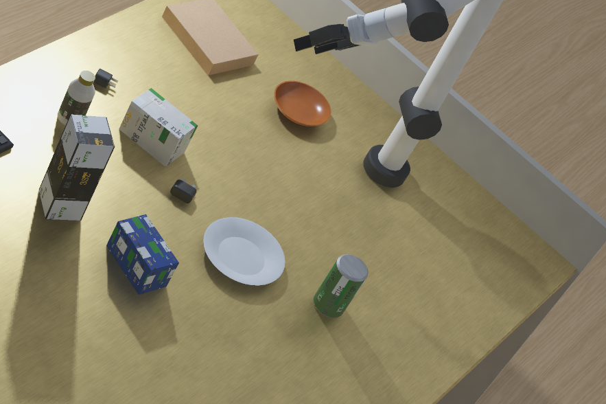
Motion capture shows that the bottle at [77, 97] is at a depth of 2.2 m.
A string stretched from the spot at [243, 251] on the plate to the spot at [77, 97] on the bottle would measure 0.32 m.
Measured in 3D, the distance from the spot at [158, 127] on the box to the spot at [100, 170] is 0.2 m.
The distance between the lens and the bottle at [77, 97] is 2.2 m.
